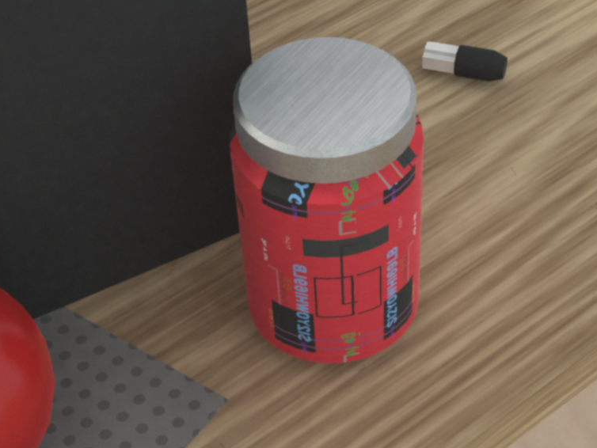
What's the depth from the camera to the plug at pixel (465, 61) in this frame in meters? 0.59 m, roughly.
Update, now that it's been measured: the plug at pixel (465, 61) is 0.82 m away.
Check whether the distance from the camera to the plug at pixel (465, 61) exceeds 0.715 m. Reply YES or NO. YES
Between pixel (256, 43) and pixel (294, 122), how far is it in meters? 0.292 m
